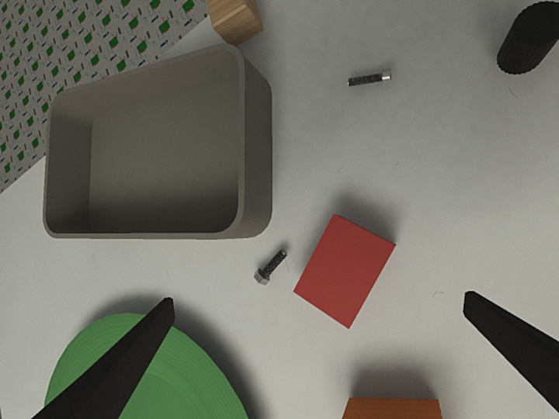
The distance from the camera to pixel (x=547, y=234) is 13.6 centimeters.
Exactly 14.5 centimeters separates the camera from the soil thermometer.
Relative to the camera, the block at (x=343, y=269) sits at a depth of 15.2 centimeters.
